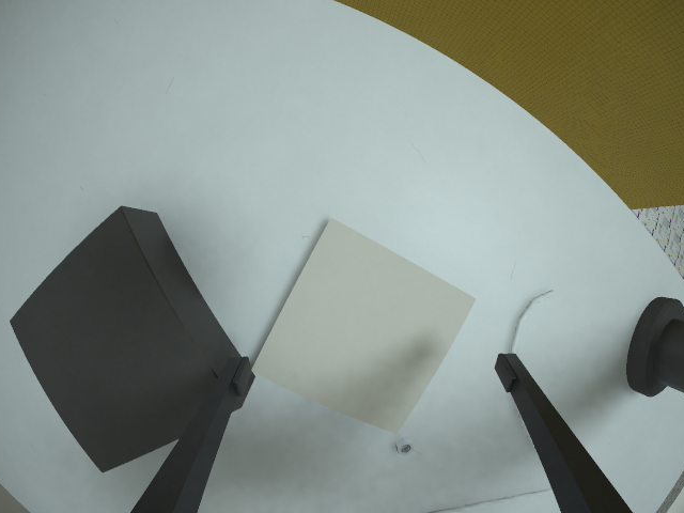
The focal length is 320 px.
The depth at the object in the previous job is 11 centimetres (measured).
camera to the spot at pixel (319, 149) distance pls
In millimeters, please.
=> The spot at pixel (319, 149) sits about 161 mm away.
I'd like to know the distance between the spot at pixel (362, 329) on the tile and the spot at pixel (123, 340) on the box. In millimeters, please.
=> 117 mm or so.
